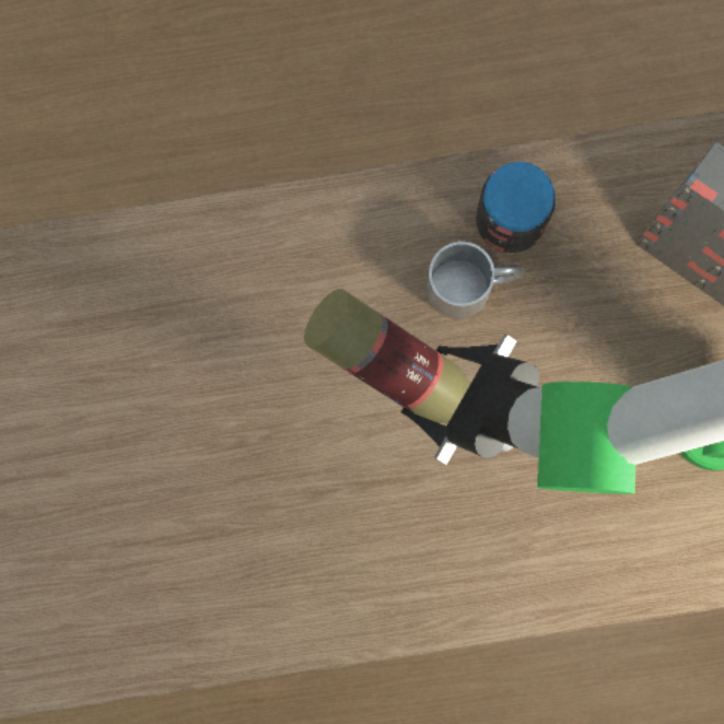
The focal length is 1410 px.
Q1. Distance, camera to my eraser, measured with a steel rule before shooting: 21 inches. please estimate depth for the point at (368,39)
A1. ~101.1 inches

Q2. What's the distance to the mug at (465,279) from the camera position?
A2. ~63.6 inches

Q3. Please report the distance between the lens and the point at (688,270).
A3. ~62 inches

